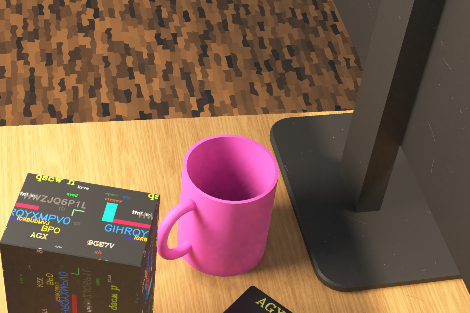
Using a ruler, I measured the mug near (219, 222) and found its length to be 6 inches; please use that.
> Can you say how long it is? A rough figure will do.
6 inches
